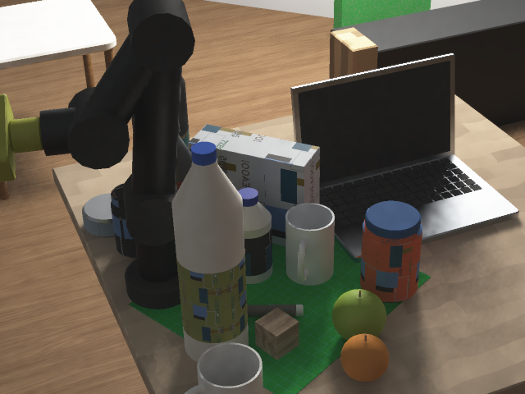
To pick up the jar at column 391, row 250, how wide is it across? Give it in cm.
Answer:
8.1 cm.
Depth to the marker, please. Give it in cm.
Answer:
133.6 cm.
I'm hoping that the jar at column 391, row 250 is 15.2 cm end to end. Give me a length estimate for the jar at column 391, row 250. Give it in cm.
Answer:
14.5 cm.
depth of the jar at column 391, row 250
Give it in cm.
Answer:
130.5 cm.
